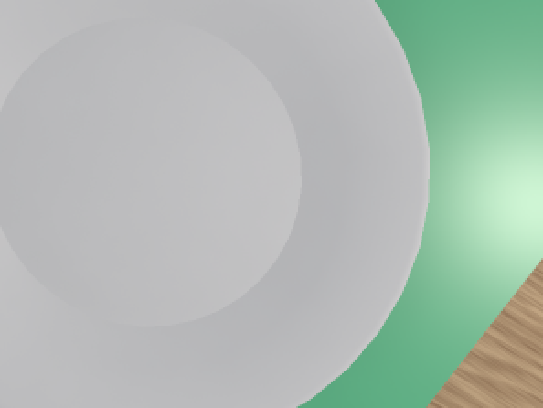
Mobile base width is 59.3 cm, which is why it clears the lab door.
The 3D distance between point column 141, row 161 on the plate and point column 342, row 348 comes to 11.2 cm.
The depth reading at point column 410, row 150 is 31 cm.
